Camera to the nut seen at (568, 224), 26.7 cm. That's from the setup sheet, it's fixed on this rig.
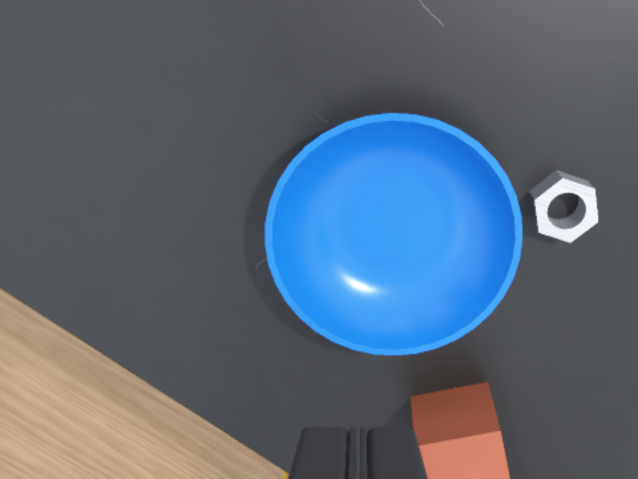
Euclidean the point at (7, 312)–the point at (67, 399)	11.7 cm
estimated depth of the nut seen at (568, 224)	26.7 cm
